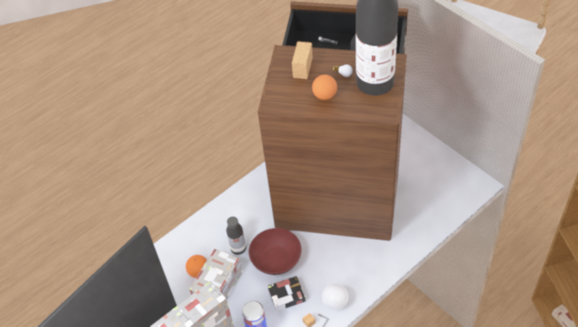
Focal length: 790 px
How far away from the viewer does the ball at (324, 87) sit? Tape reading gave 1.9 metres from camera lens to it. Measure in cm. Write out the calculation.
Depth = 190.0 cm (your figure)
No estimate is needed, so the answer is 190.0 cm.
